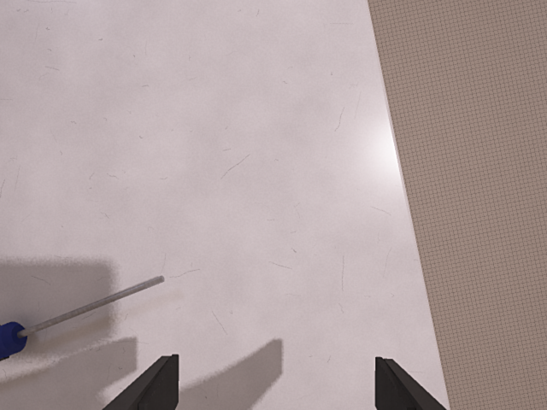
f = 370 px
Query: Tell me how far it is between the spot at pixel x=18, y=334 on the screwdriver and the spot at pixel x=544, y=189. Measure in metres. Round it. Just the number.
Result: 1.27
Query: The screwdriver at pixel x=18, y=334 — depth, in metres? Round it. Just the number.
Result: 0.2
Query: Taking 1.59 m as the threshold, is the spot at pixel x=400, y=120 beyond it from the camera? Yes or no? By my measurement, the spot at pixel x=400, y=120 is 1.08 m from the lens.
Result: No
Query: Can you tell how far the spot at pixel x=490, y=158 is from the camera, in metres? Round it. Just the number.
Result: 1.07
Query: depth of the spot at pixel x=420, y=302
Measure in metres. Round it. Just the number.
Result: 0.2
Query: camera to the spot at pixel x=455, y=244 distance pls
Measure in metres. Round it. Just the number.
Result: 1.08
